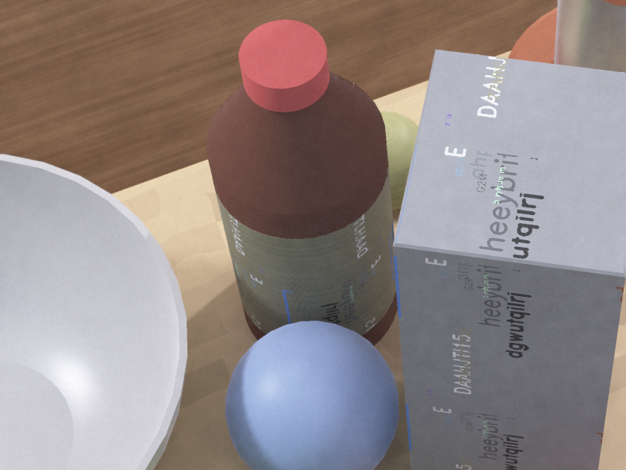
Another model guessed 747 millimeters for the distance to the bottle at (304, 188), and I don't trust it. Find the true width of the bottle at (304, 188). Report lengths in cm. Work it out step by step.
Depth ~ 61.6 cm
Endpoints: (215, 191), (389, 177)
Size in pixels = sqrt((389 - 215)**2 + (191 - 177)**2) = 175 px
Focal length ~ 1680 px
True size = depth * size in pixels / focal length = 61.6 * 175 / 1680 = 6.4 cm
